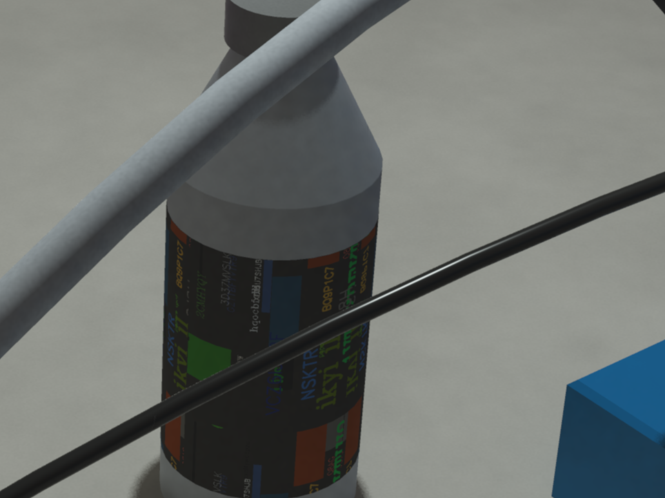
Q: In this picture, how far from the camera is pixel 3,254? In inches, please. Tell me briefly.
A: Along the camera's viewing axis, pixel 3,254 is 29.4 inches out.
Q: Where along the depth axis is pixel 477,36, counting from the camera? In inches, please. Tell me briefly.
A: The depth at pixel 477,36 is 36.1 inches.
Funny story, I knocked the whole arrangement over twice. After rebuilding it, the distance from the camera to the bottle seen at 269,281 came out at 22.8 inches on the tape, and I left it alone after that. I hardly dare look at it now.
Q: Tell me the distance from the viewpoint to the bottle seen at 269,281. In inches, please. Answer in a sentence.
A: The range from the camera to the bottle seen at 269,281 is 22.8 inches.
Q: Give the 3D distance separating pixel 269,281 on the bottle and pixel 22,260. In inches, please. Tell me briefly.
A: Pixel 269,281 on the bottle and pixel 22,260 are 10.1 inches apart.
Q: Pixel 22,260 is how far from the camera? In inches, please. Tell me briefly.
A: The camera sees pixel 22,260 at a depth of 12.7 inches.
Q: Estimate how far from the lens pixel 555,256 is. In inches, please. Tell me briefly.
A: The distance between the lens and pixel 555,256 is 30.3 inches.
